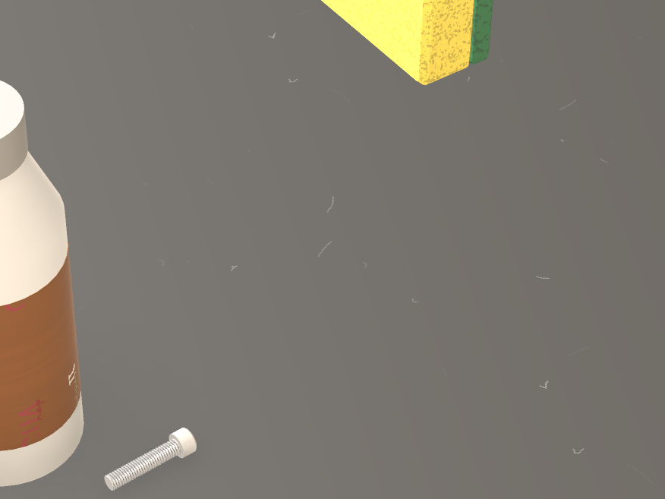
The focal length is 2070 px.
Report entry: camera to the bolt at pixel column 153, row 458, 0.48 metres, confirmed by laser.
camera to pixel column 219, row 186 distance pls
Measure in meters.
~0.56 metres
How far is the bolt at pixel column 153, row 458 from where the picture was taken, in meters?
0.48 metres
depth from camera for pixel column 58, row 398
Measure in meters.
~0.47 metres
